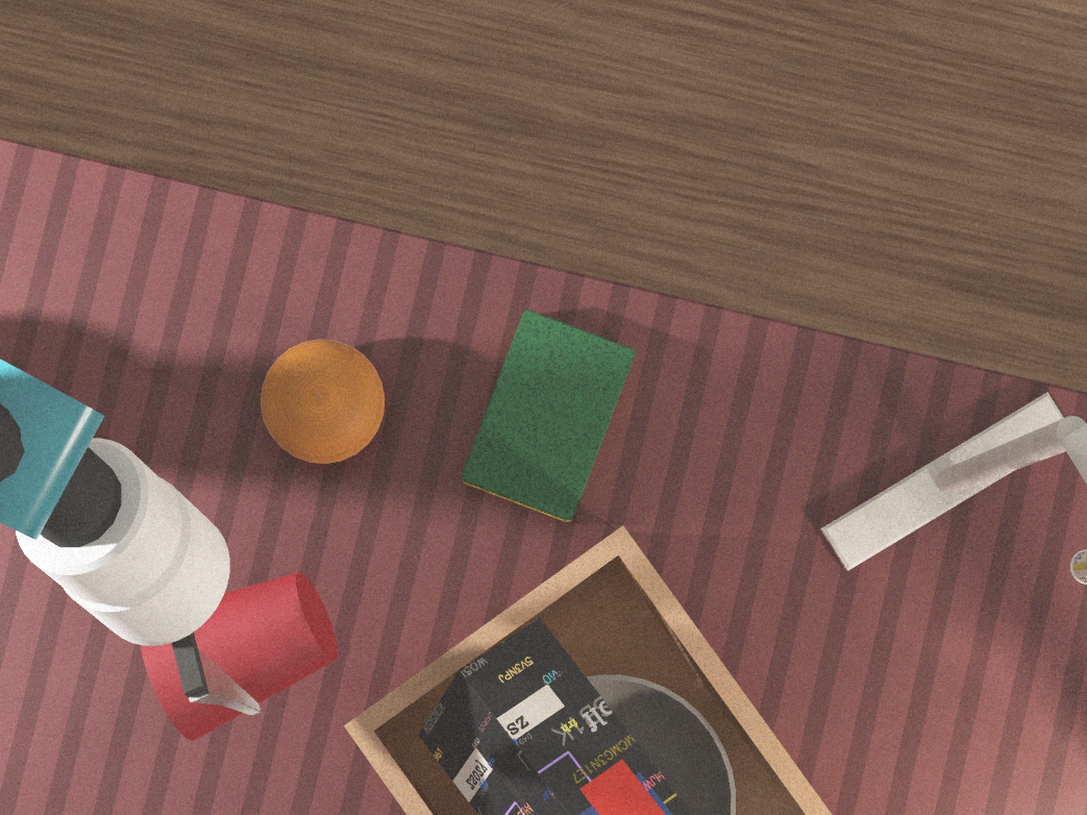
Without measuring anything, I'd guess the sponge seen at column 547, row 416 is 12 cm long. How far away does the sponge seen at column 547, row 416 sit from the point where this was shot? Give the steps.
Physical size ≈ 11.2 cm
Opposite edges: (514, 502), (580, 329)
Size in pixels = √((580 - 514)² + (502 - 329)²) = 185 px
Focal length ≈ 3020 px
Depth = focal length × physical size / size in pixels = 3020 × 11.2 / 185 = 182.8 cm
